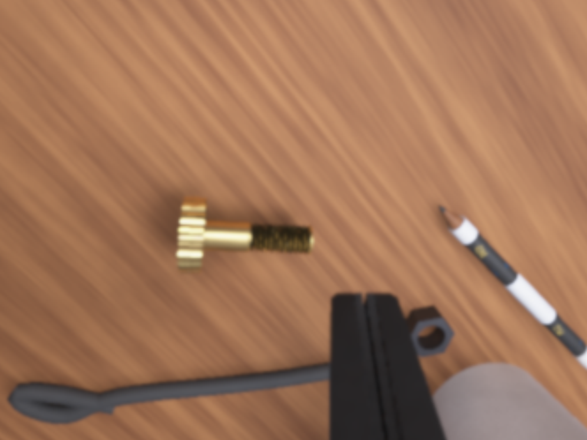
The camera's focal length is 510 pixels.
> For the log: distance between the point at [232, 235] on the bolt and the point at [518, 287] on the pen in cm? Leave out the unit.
11.1
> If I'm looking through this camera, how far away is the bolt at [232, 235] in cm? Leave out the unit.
16.4
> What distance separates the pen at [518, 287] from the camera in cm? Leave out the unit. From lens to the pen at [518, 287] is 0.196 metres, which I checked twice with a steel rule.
19.6
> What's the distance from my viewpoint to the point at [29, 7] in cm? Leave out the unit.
14.3
